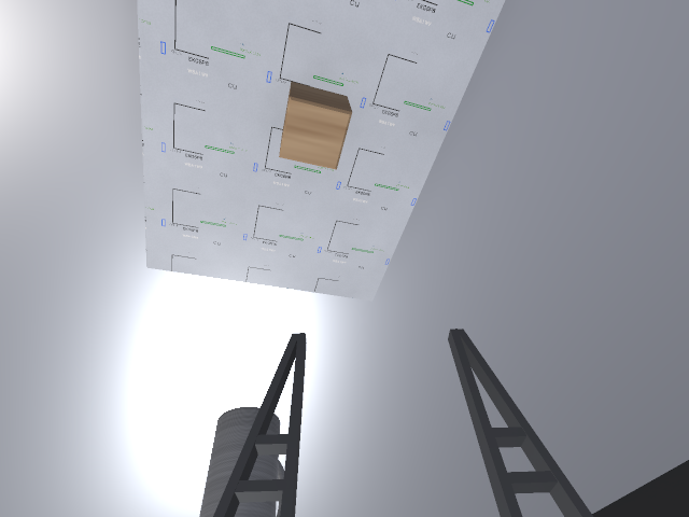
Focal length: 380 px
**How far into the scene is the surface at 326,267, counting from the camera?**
27cm

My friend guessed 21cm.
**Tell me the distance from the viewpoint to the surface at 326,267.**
27cm

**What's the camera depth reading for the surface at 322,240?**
26cm

